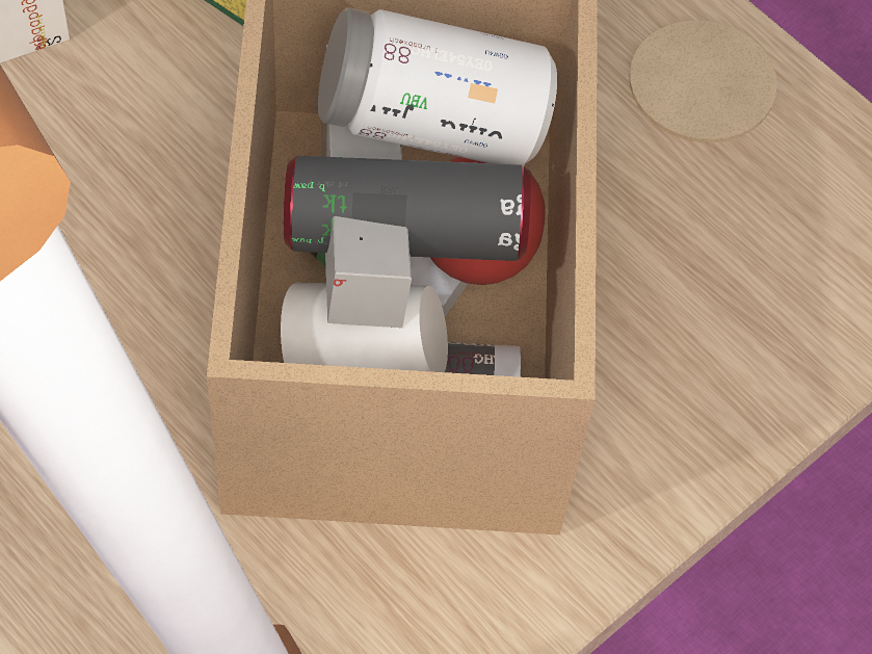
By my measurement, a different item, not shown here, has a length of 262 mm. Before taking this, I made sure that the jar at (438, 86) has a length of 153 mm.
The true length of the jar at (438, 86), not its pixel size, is 153 mm.
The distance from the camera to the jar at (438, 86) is 1295 mm.
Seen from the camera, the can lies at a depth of 1290 mm.
